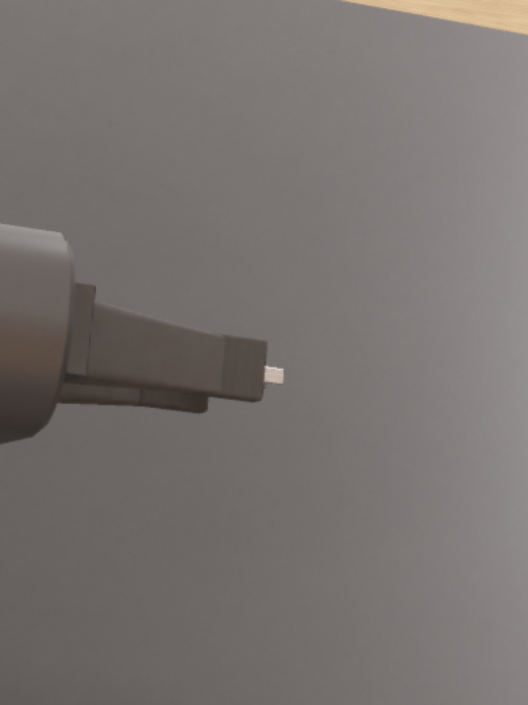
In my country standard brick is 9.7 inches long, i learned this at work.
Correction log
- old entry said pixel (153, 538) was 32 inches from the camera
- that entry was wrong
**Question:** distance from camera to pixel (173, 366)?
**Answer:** 24.4 inches

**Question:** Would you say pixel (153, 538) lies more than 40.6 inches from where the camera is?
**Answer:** no

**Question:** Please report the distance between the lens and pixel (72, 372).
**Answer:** 22.9 inches

